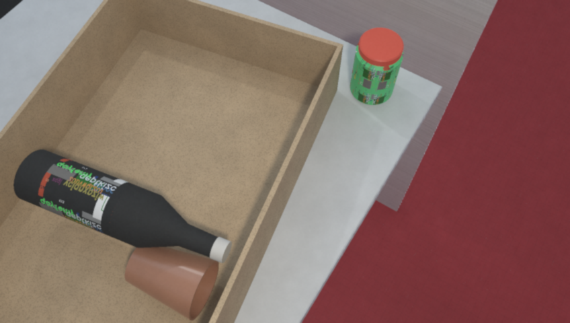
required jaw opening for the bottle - 2.9 in
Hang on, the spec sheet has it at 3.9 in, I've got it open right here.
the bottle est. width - 3.9 in
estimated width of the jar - 3.8 in
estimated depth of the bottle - 35.1 in
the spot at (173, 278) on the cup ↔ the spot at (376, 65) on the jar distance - 23.2 in
